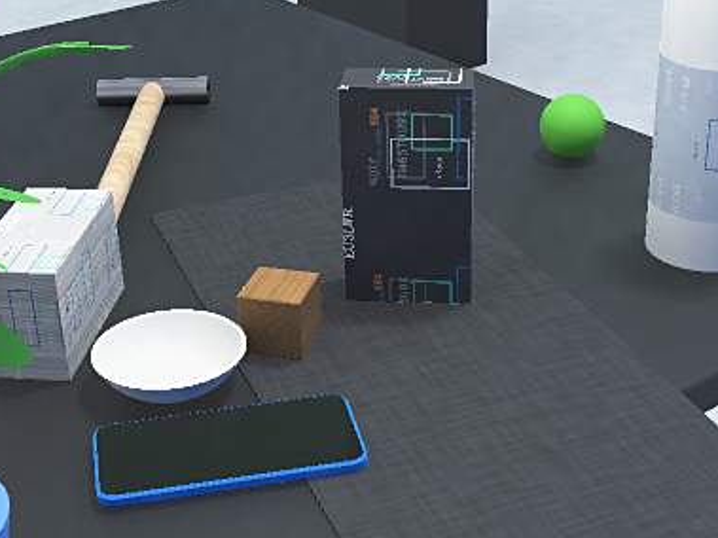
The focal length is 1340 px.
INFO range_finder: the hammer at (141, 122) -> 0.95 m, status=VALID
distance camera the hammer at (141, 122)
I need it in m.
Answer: 0.95 m.
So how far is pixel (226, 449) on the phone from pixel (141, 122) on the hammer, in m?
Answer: Straight line: 0.401 m.
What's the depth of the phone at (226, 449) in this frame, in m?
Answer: That's 0.609 m.
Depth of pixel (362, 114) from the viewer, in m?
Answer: It's 0.691 m away.
